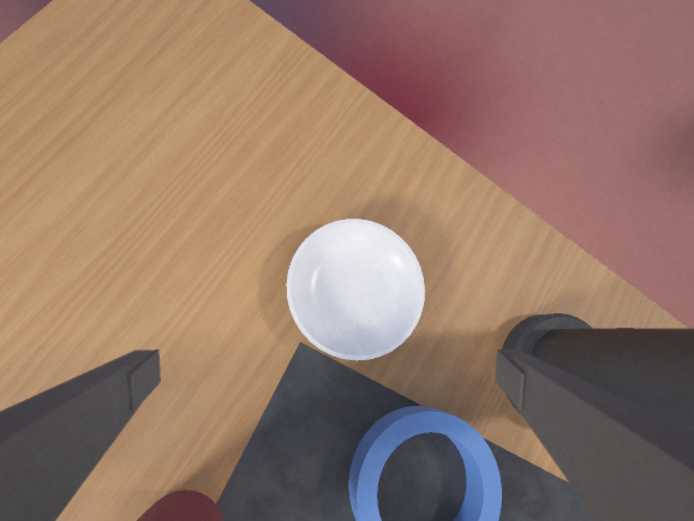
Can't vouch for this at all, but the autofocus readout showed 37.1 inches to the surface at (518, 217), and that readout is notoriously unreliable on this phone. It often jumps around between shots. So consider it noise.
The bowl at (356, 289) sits 12.4 inches from the camera.
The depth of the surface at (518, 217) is 14.2 inches.
